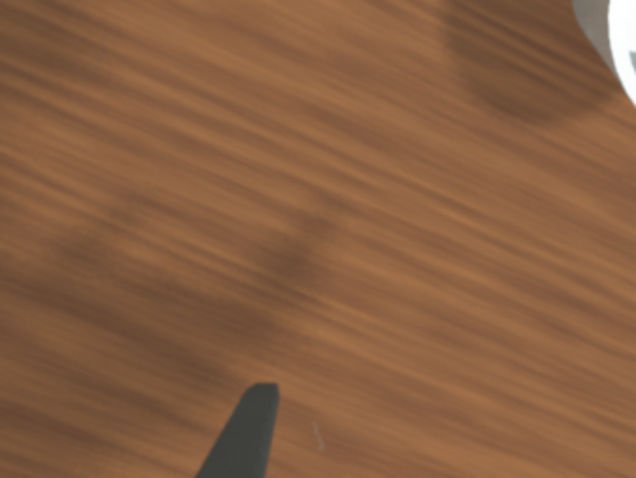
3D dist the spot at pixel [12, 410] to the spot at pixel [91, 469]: 3.7 cm
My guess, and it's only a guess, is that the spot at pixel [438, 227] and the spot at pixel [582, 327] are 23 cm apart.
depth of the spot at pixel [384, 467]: 30.6 cm
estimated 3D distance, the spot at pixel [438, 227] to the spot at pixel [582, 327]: 6.6 cm
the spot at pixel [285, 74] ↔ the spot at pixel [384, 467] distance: 15.5 cm
